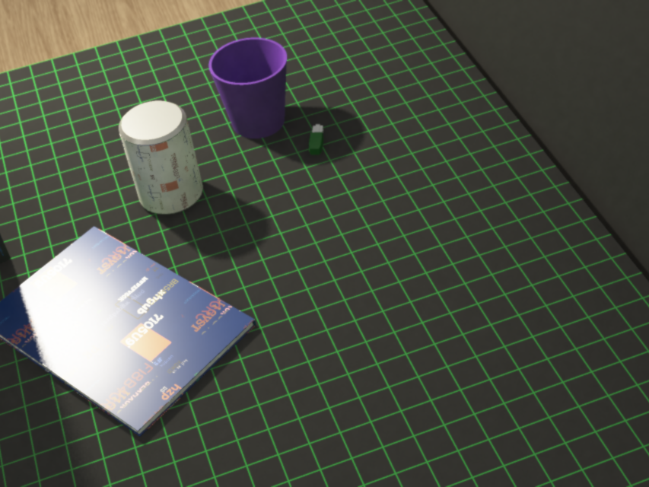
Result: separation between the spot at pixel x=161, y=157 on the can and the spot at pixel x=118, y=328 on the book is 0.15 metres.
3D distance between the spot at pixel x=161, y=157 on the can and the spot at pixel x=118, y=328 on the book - 0.15 metres
